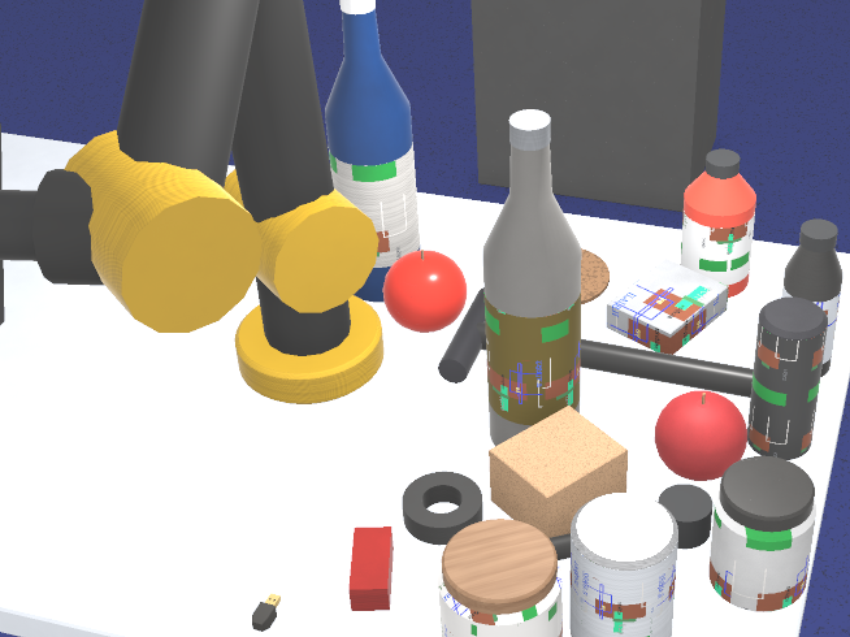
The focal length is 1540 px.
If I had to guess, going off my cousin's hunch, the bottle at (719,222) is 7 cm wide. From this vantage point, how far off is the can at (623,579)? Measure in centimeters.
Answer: 104 cm
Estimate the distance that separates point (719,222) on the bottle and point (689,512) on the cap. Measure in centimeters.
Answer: 32 cm
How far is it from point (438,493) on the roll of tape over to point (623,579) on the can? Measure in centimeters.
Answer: 24 cm
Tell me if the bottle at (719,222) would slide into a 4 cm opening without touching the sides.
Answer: no
